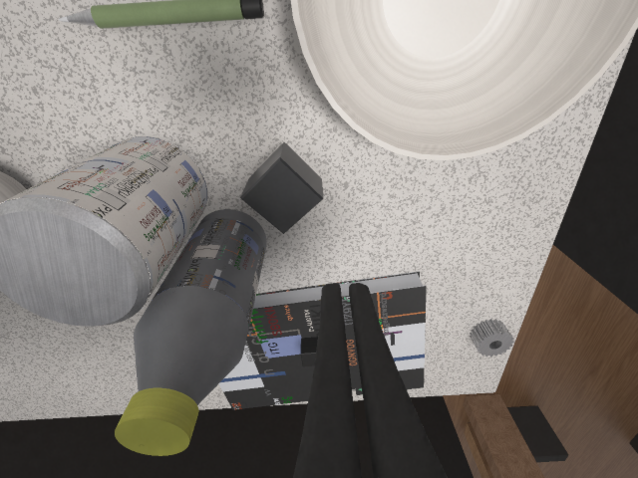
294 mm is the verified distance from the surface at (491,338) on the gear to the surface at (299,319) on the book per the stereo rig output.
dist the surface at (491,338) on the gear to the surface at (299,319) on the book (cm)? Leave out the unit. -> 29.4
